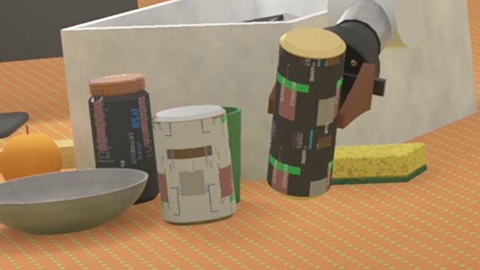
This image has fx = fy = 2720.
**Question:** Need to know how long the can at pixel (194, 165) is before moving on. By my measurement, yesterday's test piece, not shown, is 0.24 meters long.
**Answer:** 0.12 meters

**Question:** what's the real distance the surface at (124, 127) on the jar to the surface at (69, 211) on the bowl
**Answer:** 0.17 meters

